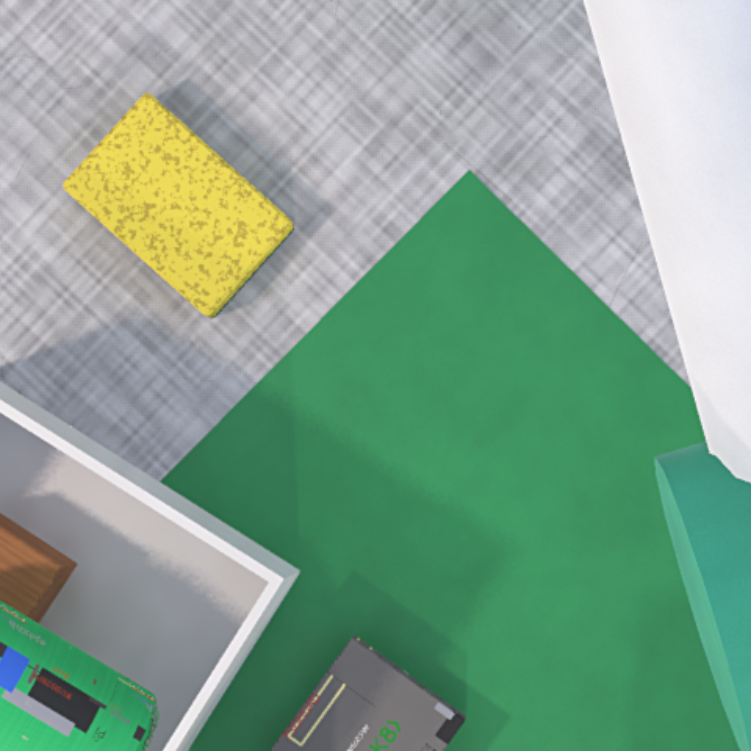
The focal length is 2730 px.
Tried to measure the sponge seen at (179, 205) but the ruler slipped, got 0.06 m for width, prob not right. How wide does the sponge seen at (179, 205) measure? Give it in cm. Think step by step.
Depth ≈ 144.2 cm
Opposite edges: (136, 252), (221, 158)
Apparent size = √((221 - 136)² + (252 - 158)²) = 127 px
Actual size = depth × apparent size / focal length = 144.2 × 127 / 2730 = 6.7 cm
